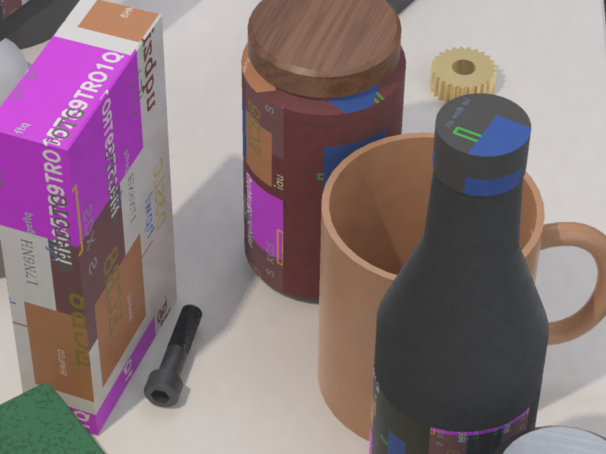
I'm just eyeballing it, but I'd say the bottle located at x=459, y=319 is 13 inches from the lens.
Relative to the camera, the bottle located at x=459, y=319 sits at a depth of 24.5 inches.
